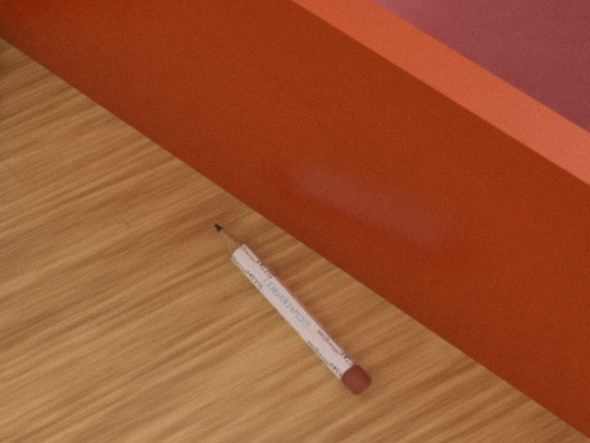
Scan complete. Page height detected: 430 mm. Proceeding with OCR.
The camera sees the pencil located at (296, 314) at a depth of 487 mm.
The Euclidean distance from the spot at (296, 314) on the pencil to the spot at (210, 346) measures 38 mm.
